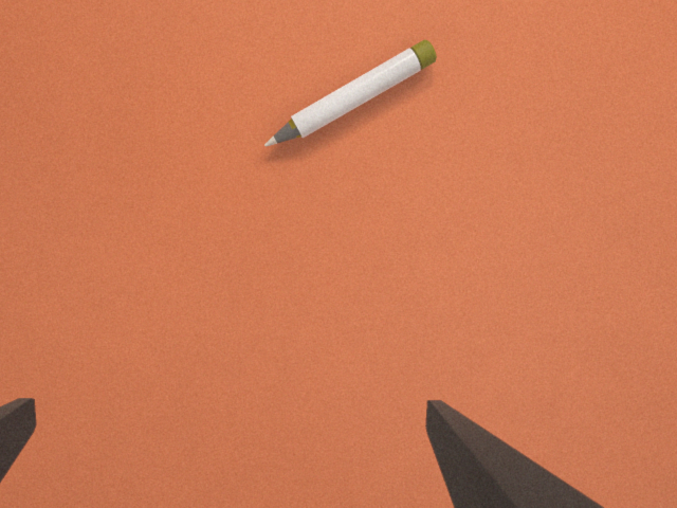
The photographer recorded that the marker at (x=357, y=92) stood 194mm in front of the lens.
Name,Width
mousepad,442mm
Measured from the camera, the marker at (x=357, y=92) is 194mm away.
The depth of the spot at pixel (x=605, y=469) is 243mm.
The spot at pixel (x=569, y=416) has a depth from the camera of 237mm.
